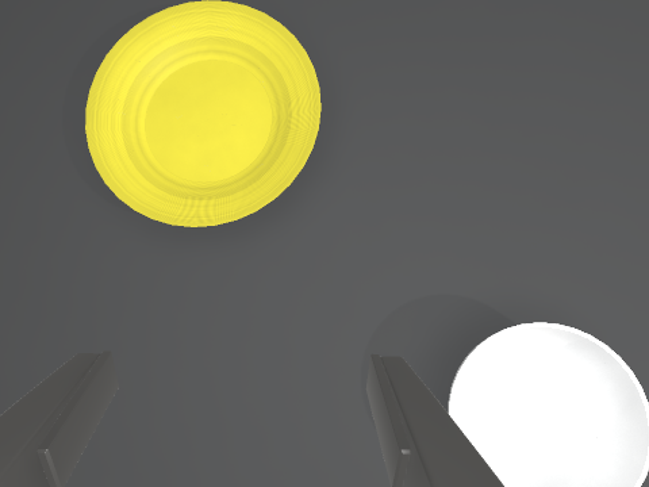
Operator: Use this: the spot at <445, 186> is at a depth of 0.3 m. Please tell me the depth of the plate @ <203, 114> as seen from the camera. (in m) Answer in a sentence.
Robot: It's 0.3 m away.
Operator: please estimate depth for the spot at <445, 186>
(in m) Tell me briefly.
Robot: Using the given value, 0.3 m.
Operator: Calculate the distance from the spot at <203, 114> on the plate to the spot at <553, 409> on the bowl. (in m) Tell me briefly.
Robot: Straight line: 0.35 m.
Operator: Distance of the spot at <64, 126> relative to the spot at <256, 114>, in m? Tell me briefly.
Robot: Straight line: 0.17 m.
